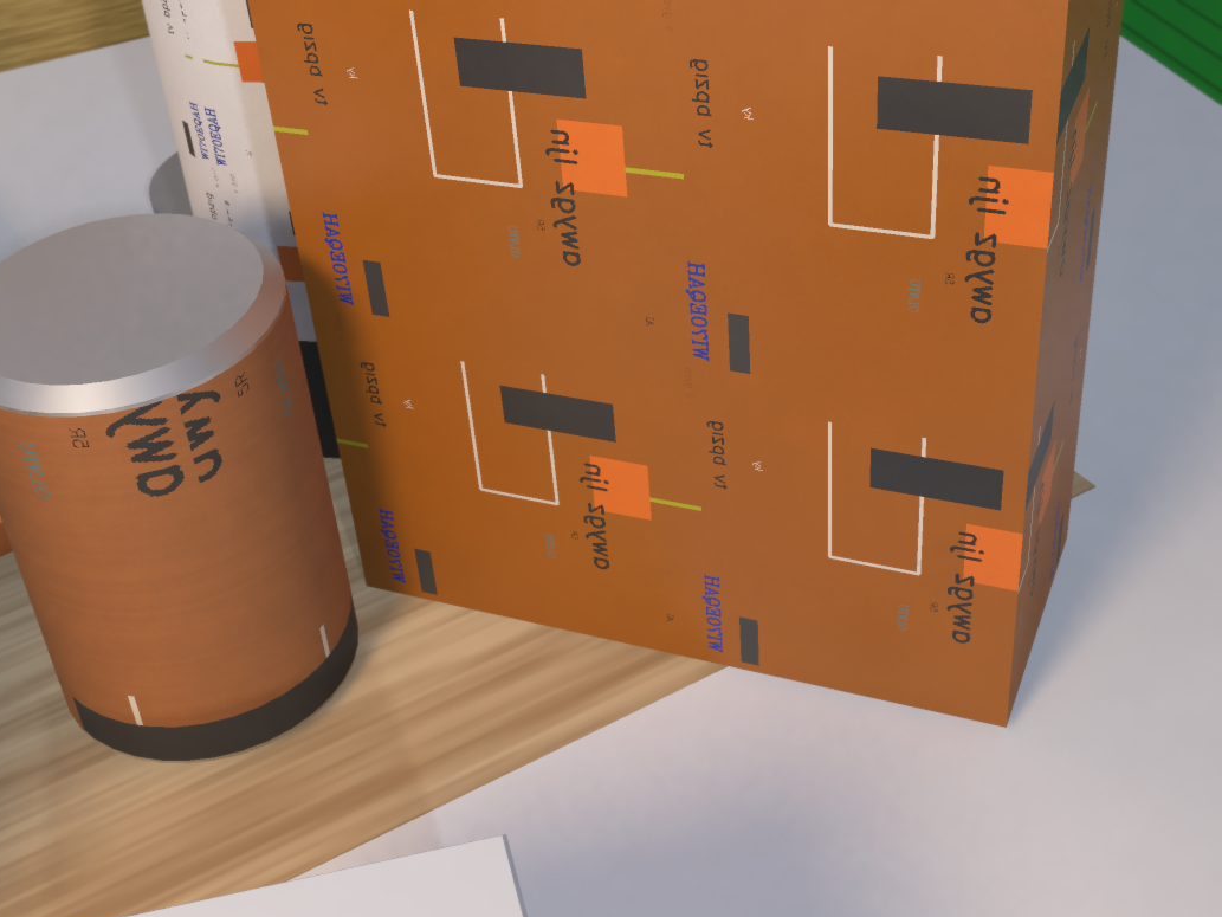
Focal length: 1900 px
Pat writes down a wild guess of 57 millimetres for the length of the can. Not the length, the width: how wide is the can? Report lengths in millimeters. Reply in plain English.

I'd say 71 millimetres.

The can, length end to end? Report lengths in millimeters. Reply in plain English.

close to 126 millimetres

